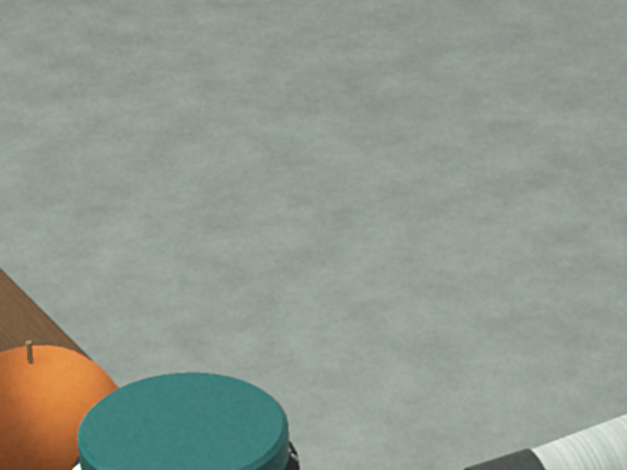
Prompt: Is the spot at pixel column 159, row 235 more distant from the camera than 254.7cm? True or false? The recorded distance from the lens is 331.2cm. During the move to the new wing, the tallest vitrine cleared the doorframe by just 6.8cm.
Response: True.

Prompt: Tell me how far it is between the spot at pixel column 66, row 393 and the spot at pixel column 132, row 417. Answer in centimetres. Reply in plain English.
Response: As the crow flies, the spot at pixel column 66, row 393 to the spot at pixel column 132, row 417 is 10.5cm.

